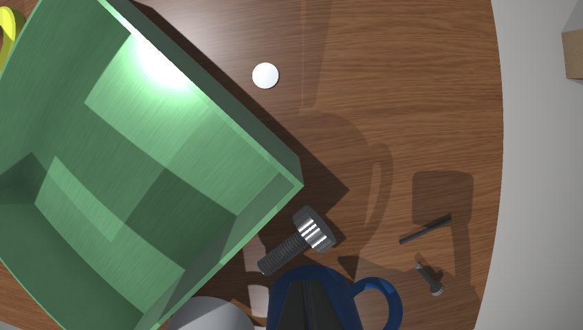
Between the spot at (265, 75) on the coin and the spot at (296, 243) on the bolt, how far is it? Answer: ~13.2 cm
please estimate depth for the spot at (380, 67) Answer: ~22.2 cm
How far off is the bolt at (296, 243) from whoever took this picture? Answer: ~22.3 cm
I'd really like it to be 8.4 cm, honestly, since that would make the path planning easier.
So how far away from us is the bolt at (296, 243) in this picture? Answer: ~22.3 cm
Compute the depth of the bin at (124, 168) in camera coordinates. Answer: ~23.3 cm
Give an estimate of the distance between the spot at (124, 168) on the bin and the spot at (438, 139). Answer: ~27.5 cm
